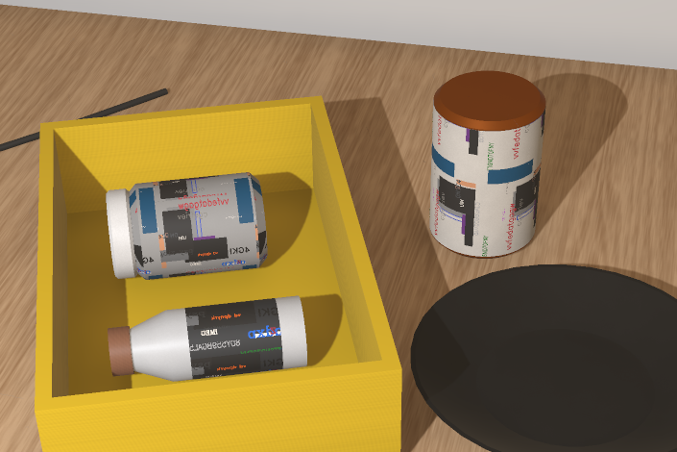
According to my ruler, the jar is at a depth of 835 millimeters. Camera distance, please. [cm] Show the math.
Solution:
Distance from the camera: about 83.5 cm (as stated)
There's nothing to calculate: the depth is 83.5 cm.
